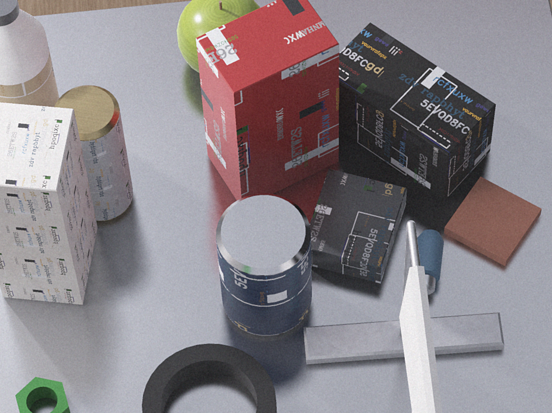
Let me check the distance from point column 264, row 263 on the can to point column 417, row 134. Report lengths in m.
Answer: 0.19 meters
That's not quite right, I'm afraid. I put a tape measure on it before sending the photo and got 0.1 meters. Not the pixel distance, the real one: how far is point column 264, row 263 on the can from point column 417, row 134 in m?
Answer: 0.1 meters
